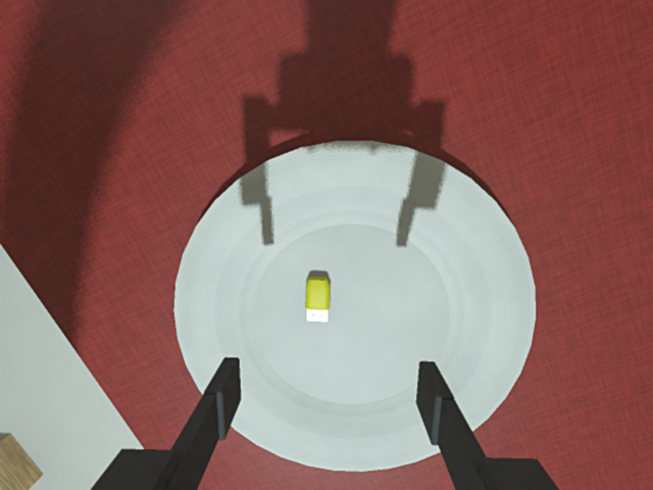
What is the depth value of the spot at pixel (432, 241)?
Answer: Approx. 21.3 centimeters
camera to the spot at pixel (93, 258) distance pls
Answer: Approx. 23.4 centimeters
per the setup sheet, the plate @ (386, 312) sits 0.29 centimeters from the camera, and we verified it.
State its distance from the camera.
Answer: It looks closer to 23 centimeters, so I'd double-check that 0.29 centimeters.
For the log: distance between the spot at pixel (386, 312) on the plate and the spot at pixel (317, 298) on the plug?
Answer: Approx. 5.2 centimeters
